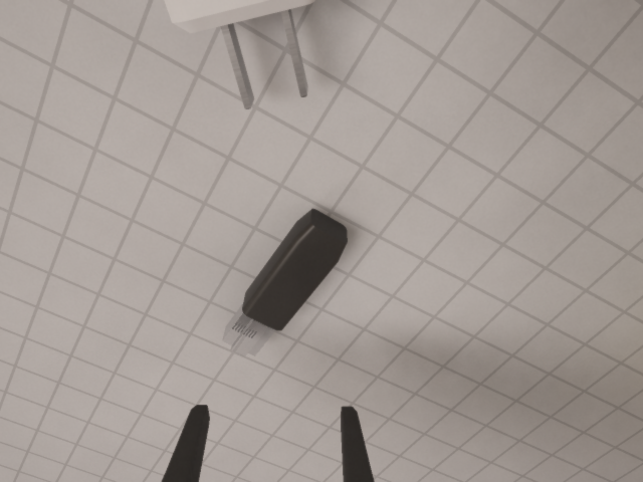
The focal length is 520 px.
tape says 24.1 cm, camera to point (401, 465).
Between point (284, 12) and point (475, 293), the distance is 11.6 cm.
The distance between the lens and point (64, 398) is 22 cm.
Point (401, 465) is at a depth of 24.1 cm.
